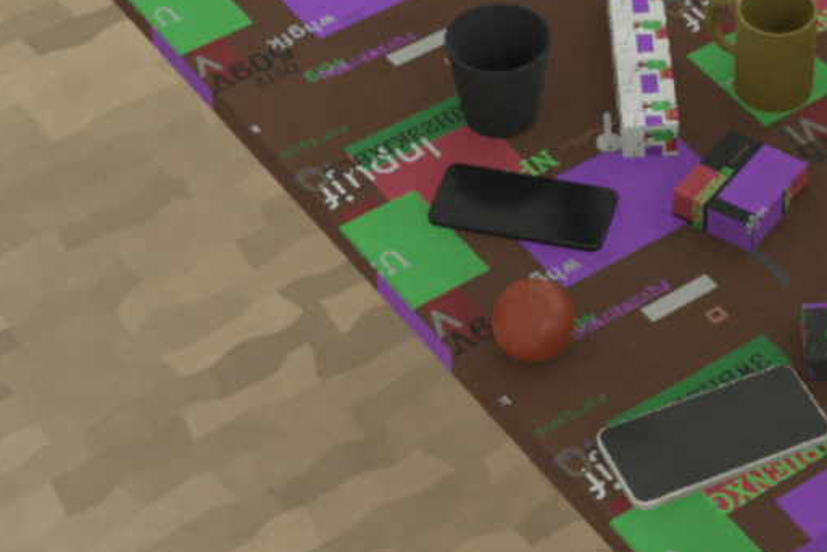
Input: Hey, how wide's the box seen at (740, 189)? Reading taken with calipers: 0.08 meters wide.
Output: 0.08 meters
